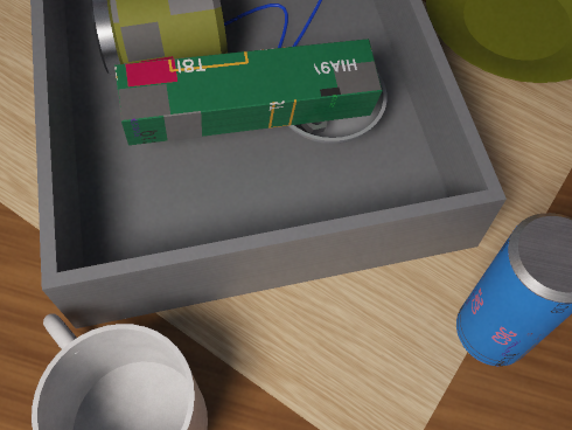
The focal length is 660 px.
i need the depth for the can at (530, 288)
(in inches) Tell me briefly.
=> That's 13.7 inches.
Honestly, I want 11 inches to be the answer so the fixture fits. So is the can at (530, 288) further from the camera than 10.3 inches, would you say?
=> yes
